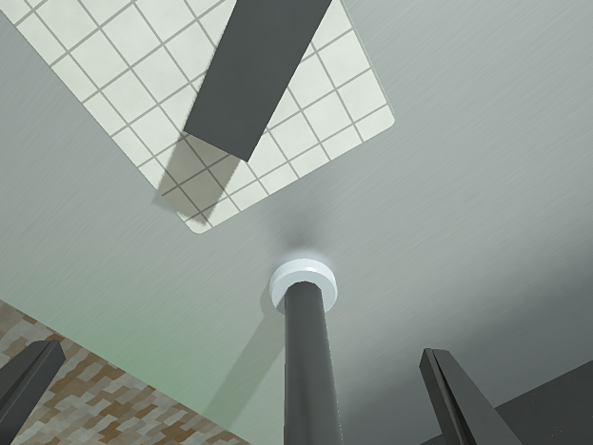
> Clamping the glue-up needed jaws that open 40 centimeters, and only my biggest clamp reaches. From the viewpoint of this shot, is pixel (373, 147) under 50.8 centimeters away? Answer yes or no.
Yes.
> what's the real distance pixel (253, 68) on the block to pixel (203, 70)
Approximately 9.4 centimeters.
